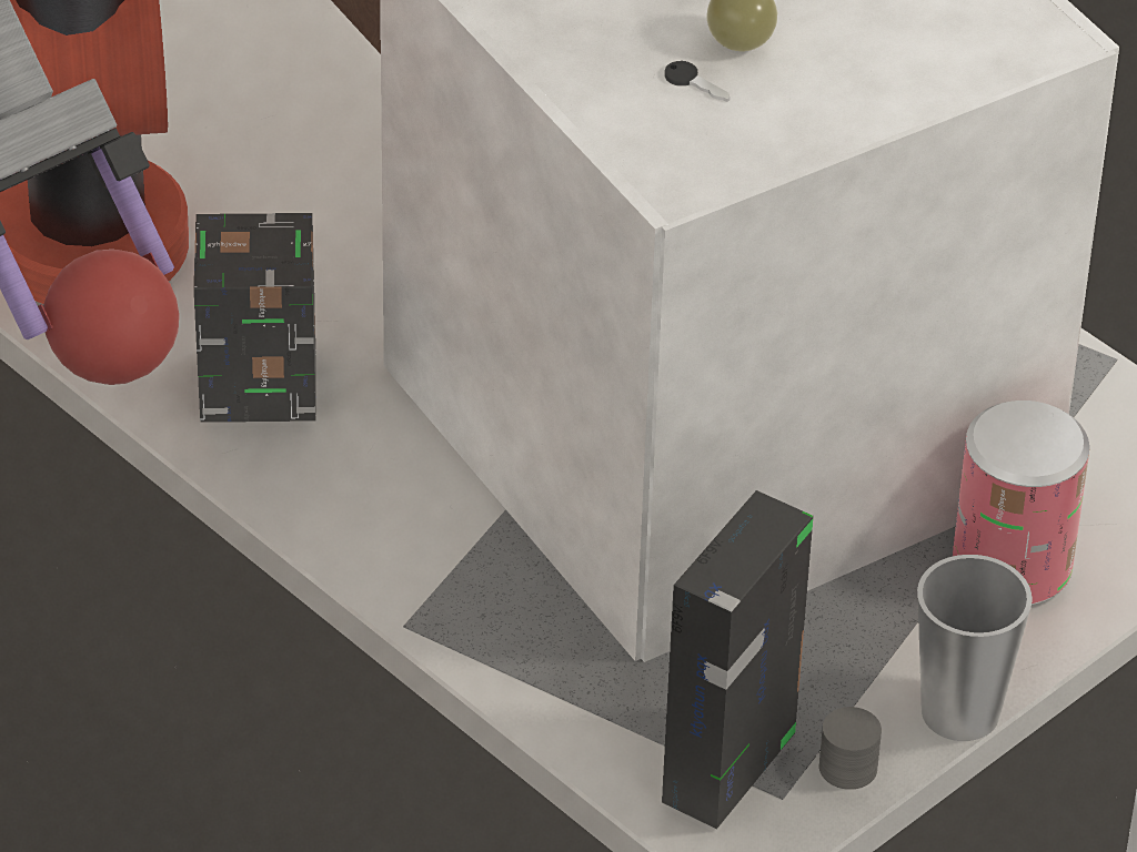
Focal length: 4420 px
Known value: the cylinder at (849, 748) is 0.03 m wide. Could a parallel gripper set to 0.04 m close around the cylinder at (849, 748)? Yes
